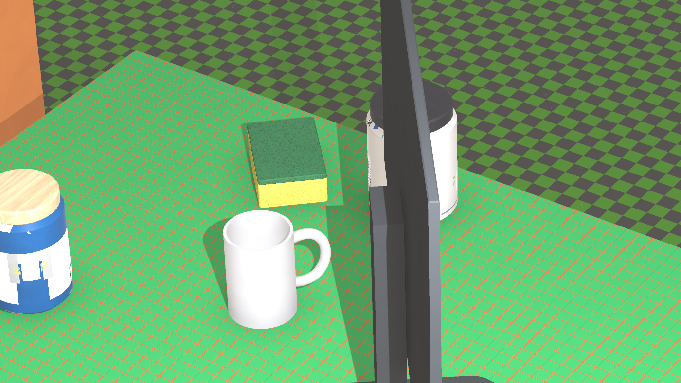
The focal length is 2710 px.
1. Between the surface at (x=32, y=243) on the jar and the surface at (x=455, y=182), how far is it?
It's about 1.4 ft.
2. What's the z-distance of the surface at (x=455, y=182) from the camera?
It's about 8.7 ft away.
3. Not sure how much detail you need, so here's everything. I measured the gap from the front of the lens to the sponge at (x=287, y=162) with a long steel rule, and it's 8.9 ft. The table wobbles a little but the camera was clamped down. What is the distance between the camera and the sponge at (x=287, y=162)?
Using the given value, 8.9 ft.
